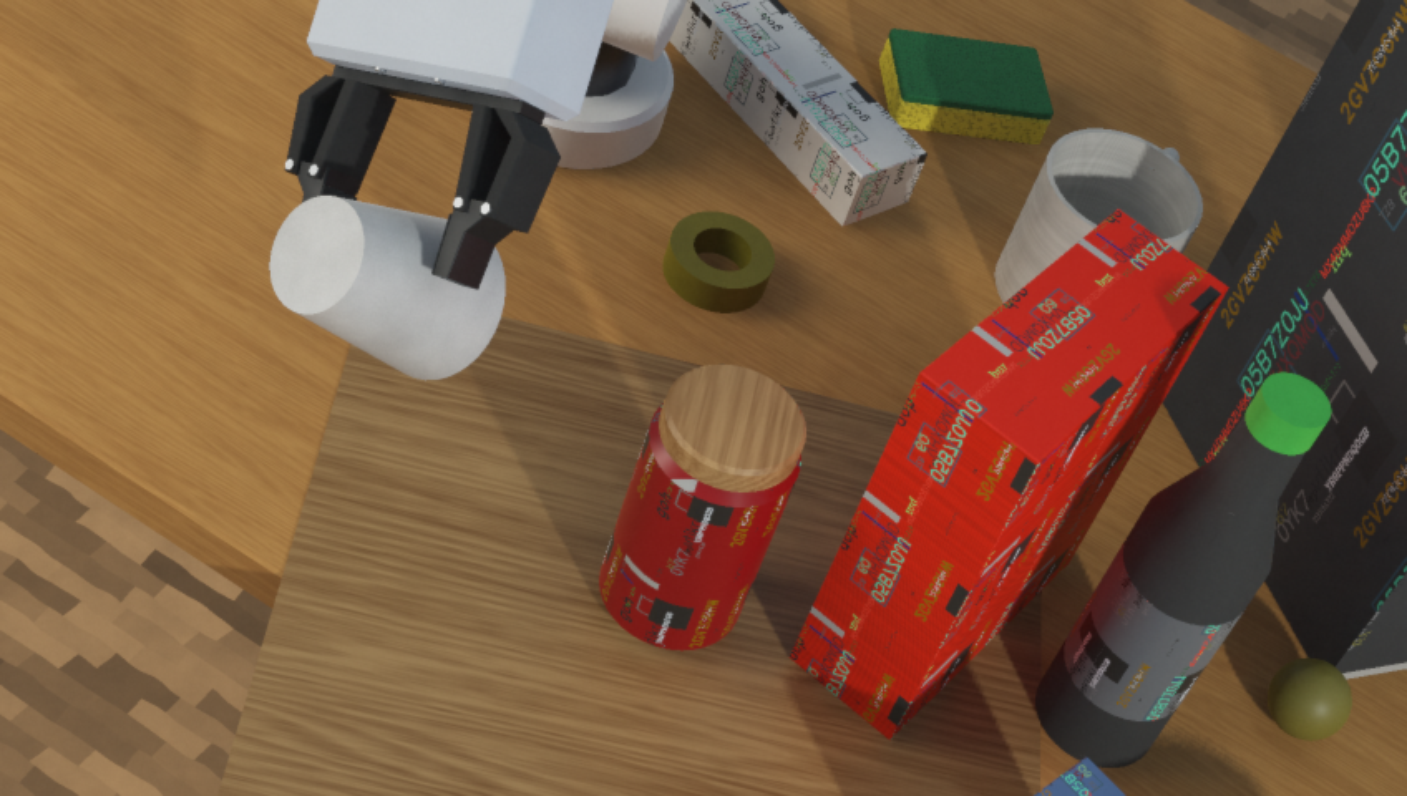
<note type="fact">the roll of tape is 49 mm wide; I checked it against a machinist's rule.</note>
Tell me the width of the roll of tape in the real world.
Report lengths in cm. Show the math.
True size = 4.9 cm, as given
Answer: 4.9 cm
